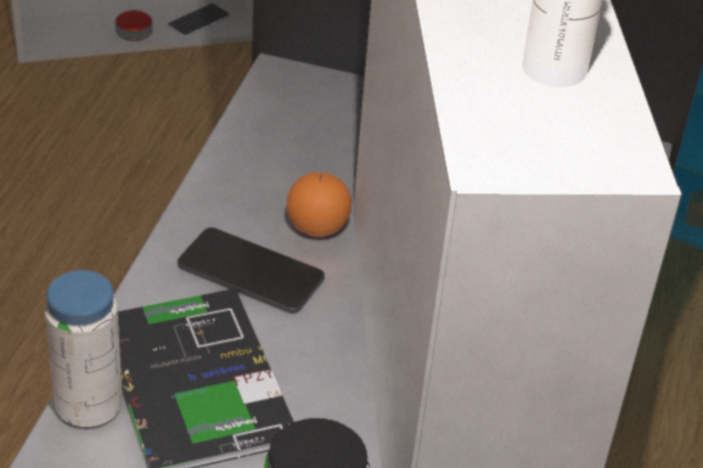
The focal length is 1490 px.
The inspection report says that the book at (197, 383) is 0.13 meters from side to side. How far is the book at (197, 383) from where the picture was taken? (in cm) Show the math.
True size ≈ 13.0 cm (as stated)
Edges: (124, 397), (268, 364)
Size in the image = √((268 - 124)² + (397 - 364)²) = 148 px
Depth = focal length × true size / size in the image = 1490 × 13.0 / 148 = 130.9 cm
